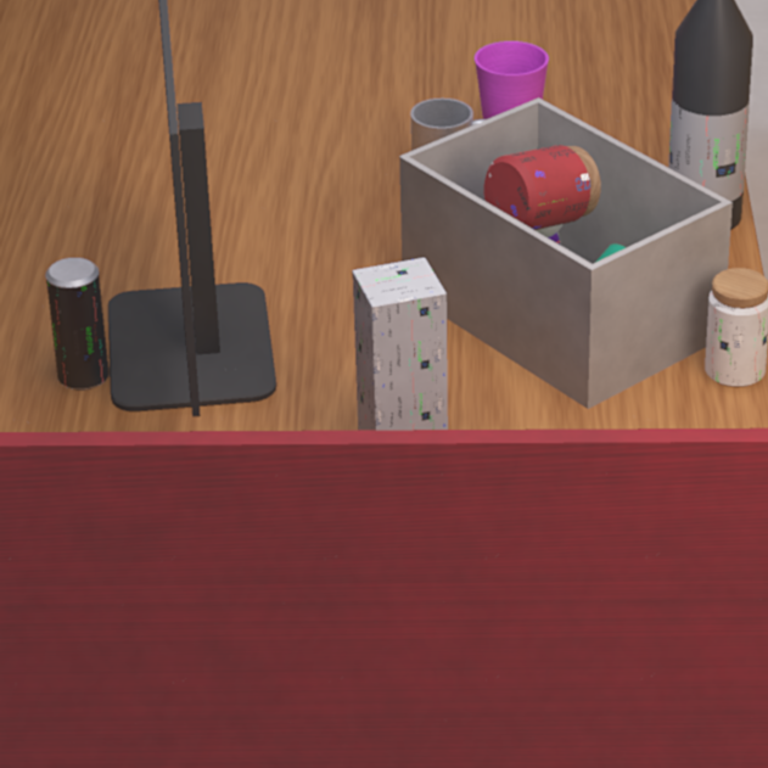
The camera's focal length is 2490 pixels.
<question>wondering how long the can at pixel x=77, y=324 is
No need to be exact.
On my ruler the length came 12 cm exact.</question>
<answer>12 cm</answer>
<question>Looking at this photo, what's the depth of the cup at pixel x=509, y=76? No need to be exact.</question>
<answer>250 cm</answer>
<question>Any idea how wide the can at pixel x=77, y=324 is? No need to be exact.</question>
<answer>4 cm</answer>
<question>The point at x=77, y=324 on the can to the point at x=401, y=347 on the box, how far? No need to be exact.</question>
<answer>31 cm</answer>
